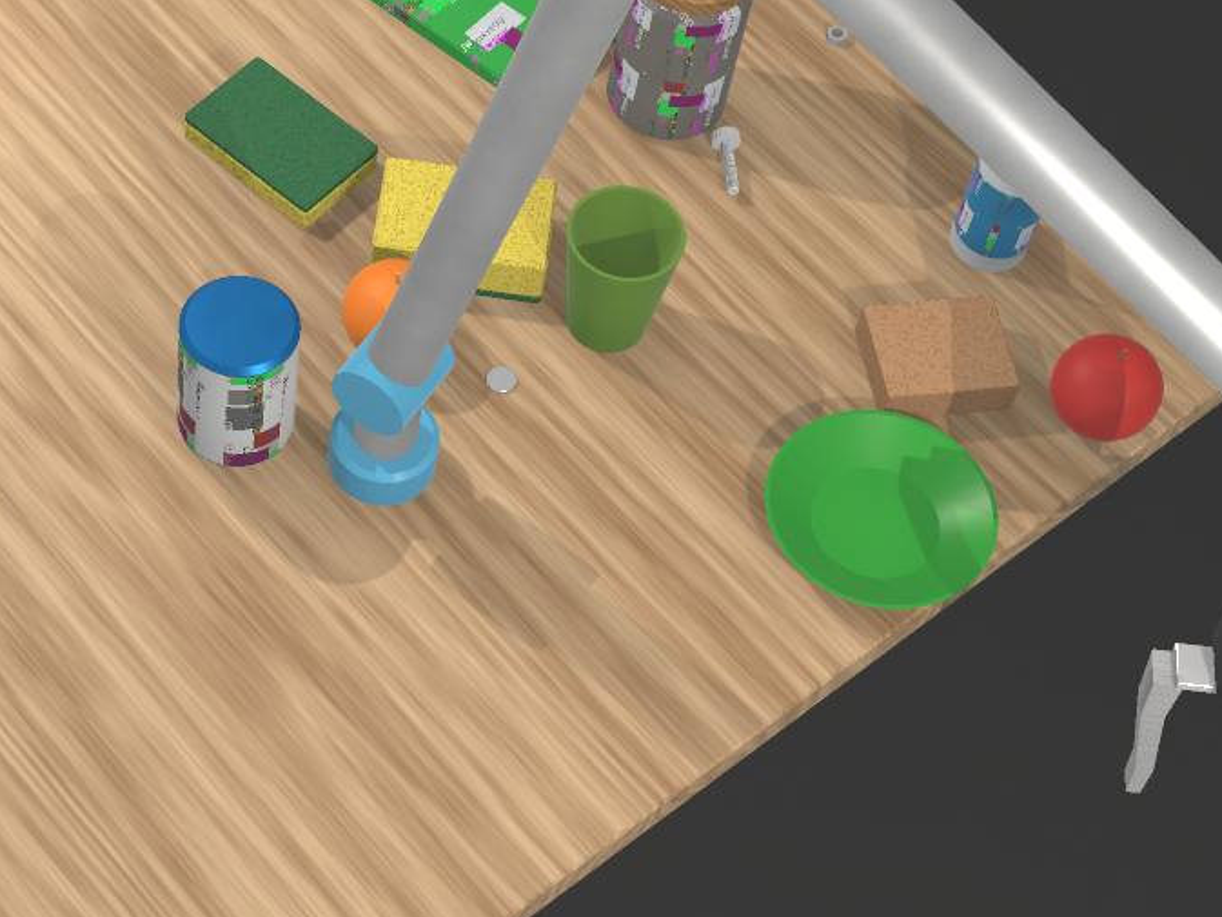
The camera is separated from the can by 1.73 m.
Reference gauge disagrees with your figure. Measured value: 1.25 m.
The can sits 1.25 m from the camera.
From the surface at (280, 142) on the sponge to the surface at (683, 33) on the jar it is 0.2 m.
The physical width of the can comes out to 0.05 m.
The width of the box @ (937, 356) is 0.07 m.
